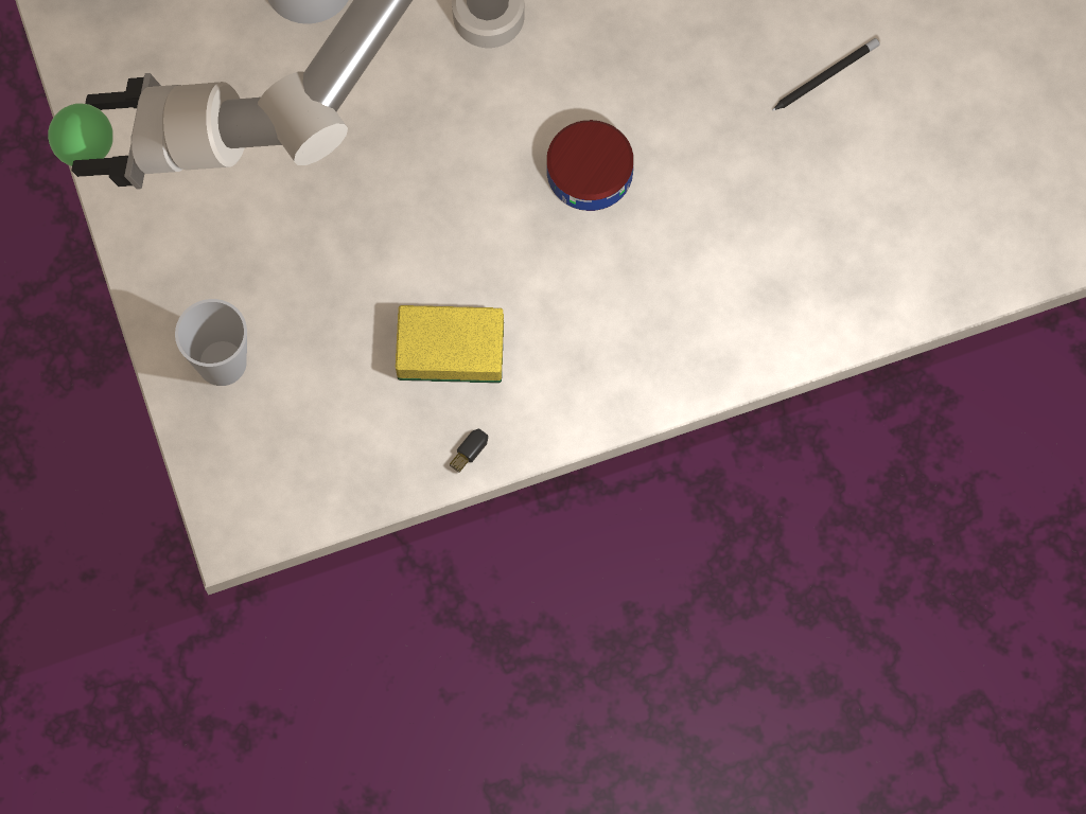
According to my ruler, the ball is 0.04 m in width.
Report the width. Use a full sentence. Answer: The width across the ball works out to 0.04 m.
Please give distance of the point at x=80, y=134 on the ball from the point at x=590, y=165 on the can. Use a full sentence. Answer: Measured point to point, the point at x=80, y=134 on the ball and the point at x=590, y=165 on the can are 0.37 m apart.
